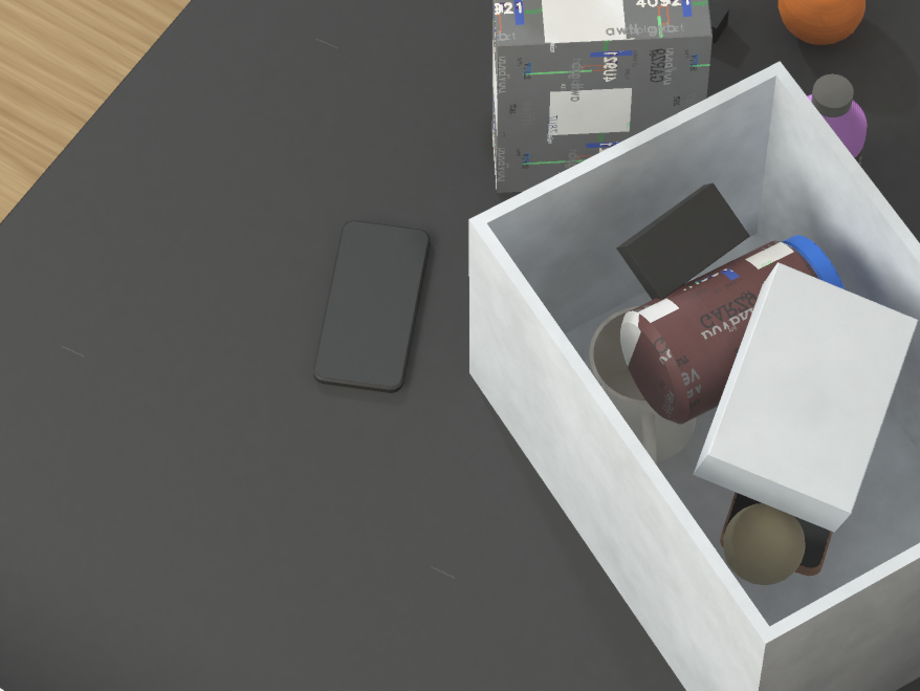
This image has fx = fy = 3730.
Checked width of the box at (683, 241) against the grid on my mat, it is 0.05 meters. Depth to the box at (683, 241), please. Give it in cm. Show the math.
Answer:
Real span = 5.0 cm (from the question)
Edges: (663, 215), (703, 270)
Span in pixels = √((703 − 663)² + (270 − 215)²) = 68 px
Depth = focal length × real span / span in pixels = 3730 × 5.0 / 68 = 274.3 cm
